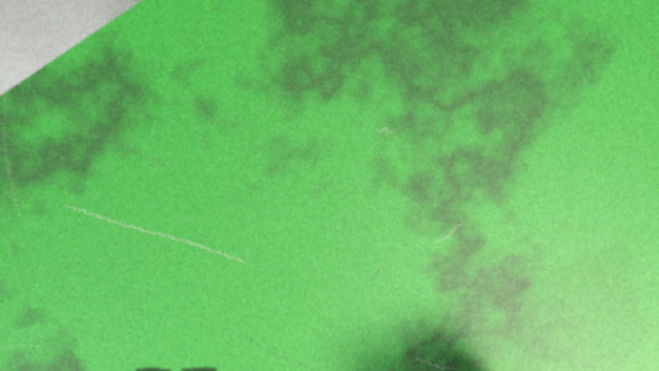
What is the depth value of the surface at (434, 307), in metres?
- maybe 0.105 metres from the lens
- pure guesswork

0.237 metres

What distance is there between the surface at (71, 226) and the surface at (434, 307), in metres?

0.113 metres

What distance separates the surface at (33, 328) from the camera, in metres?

0.227 metres

